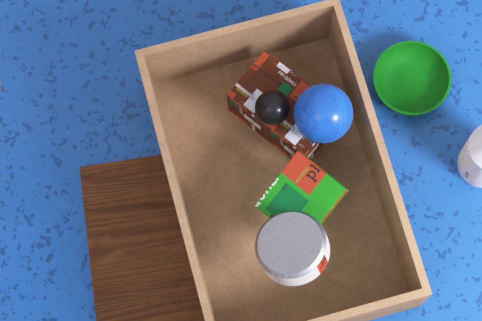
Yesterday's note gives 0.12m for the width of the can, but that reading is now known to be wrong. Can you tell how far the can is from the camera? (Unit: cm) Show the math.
Actual span ≈ 8.4 cm
Endpoints: (260, 264), (325, 232)
Span in pixels = √((325 − 260)² + (264 − 232)²) = 72 px
Focal length ≈ 1170 px
Depth = focal length × actual span ÷ span in pixels = 1170 × 8.4 ÷ 72 = 136.5 cm
